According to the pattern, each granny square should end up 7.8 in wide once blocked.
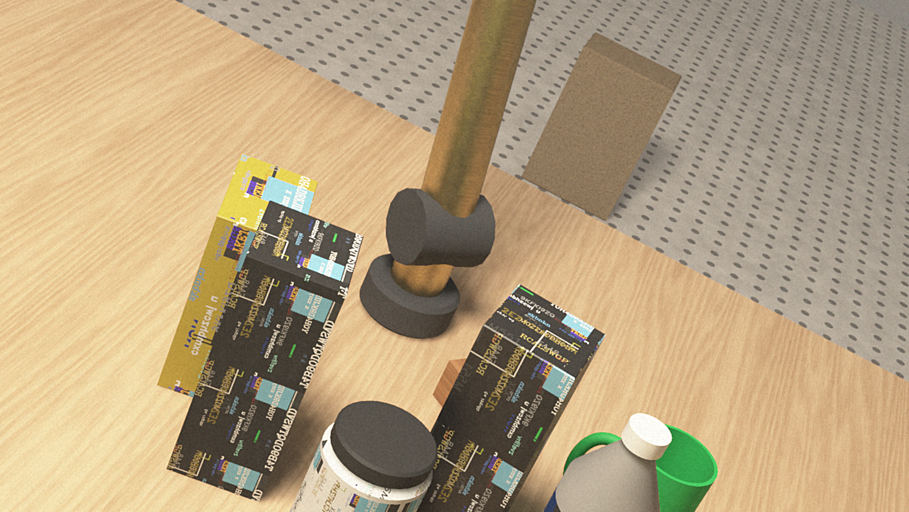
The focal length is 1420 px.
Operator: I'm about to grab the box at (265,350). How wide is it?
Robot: 2.7 in
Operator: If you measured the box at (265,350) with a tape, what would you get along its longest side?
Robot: 8.1 in
